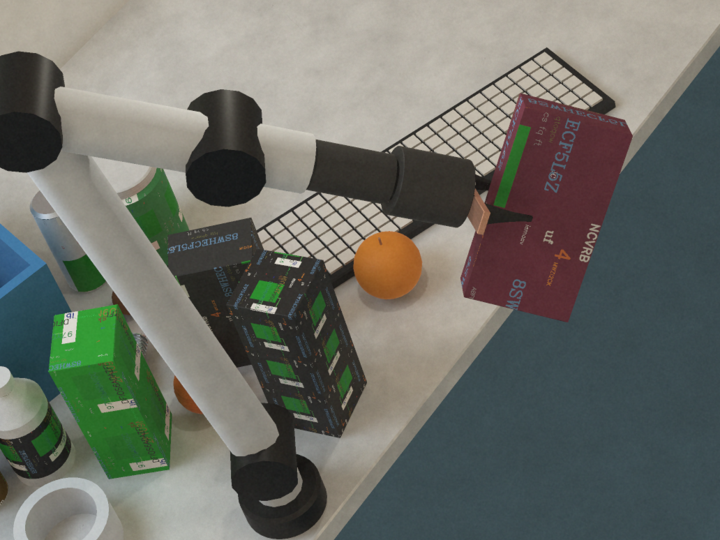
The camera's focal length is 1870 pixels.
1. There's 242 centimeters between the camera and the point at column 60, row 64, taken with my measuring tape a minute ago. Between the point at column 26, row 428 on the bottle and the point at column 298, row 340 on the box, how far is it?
Around 31 centimeters
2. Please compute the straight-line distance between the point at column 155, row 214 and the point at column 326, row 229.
Around 19 centimeters
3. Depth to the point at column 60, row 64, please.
242 centimeters
